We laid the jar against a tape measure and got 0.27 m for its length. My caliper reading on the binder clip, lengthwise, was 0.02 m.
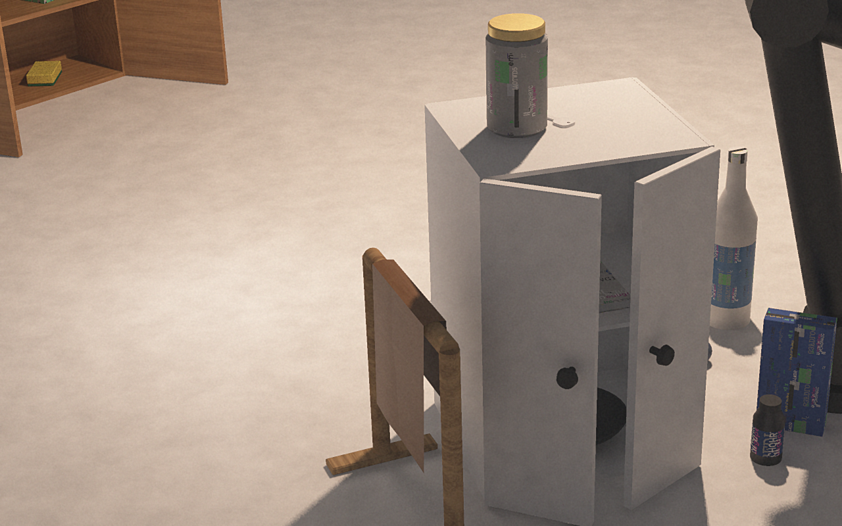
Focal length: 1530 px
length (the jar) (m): 0.27
